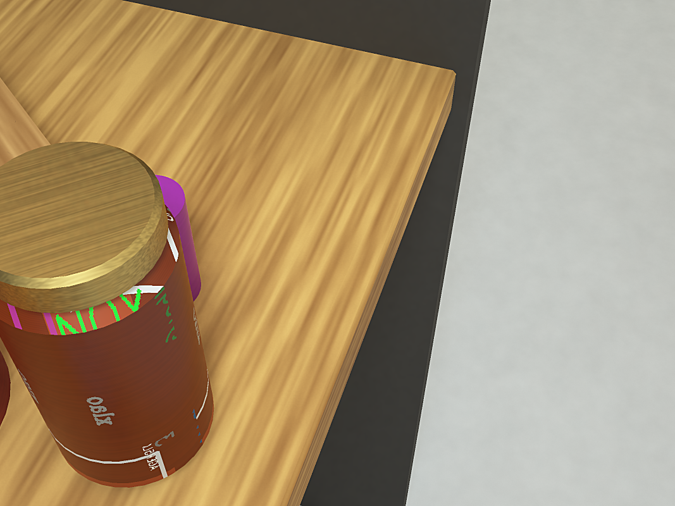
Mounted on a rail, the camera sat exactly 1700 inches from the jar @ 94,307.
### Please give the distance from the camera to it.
1700 inches can't be right. It looks like about 9.4 inches.

